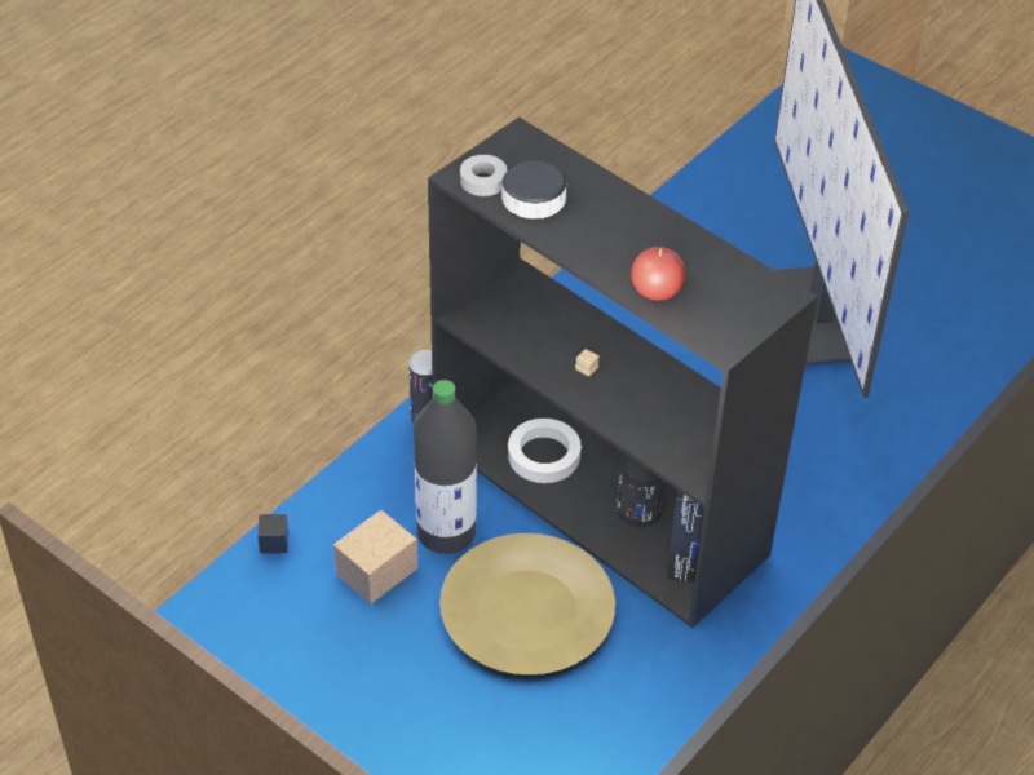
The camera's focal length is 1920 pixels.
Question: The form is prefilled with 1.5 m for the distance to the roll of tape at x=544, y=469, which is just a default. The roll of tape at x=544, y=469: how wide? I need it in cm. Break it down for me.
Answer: Depth ~ 292.3 cm
Opposite edges: (508, 450), (579, 450)
Size in the image = 579 - 508 = 71 px
True size = depth * size in the image / focal length = 292.3 * 71 / 1920 = 10.8 cm
